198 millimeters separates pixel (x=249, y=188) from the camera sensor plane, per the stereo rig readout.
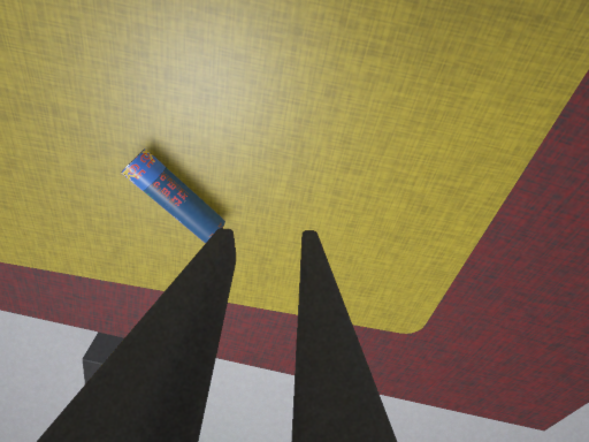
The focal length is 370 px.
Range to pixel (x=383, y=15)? That's 146 millimeters.
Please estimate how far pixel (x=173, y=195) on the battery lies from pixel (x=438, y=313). Straight line: 189 millimeters.
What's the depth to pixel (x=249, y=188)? Depth: 198 millimeters.
